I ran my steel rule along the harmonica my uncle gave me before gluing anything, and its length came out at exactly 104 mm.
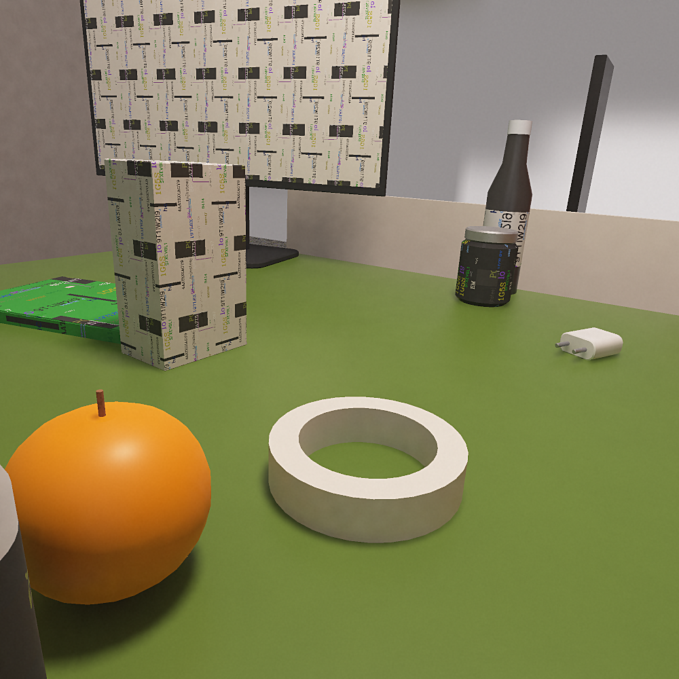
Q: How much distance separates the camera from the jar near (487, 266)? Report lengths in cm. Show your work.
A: Real size ≈ 9.9 cm
Opposite edges: (482, 306), (492, 227)
Size in pixels = √((492 - 482)² + (306 - 227)²) = 80 px
Focal length ≈ 520 px
Distance from the camera = focal length · real size / size in pixels = 520 · 9.9 / 80 = 64.3 cm
